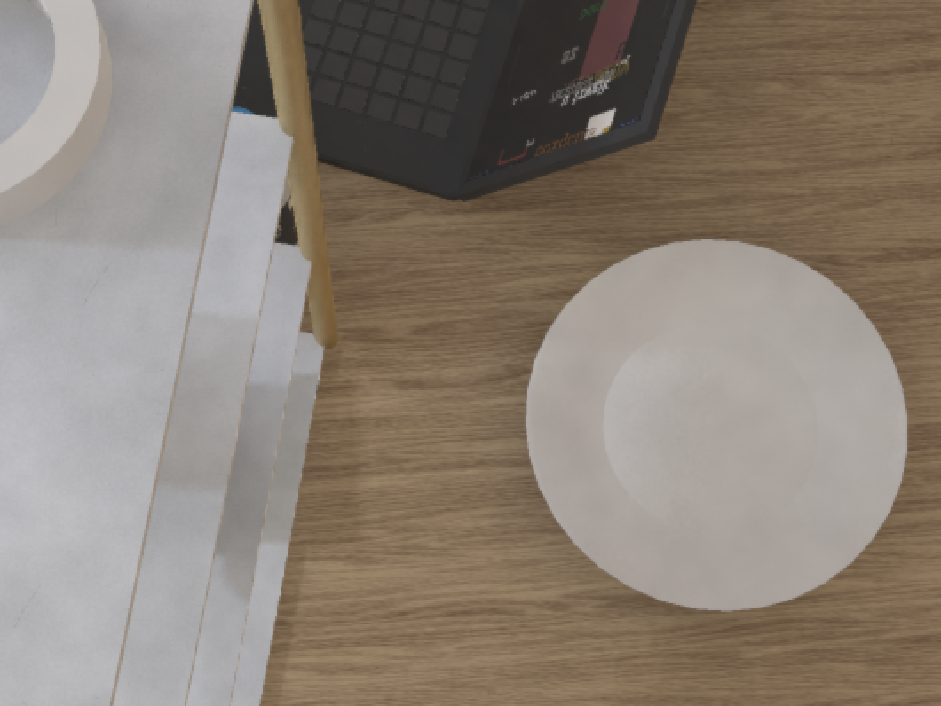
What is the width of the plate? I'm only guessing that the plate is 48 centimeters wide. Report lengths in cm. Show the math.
Depth ≈ 105.1 cm
Edge pixels: (581, 289), (853, 560)
Size in pixels = sqrt((853 - 581)^2 + (560 - 289)^2) = 384 px
Focal length ≈ 1700 px
True size = depth * size in pixels / focal length = 105.1 * 384 / 1700 = 23.7 cm
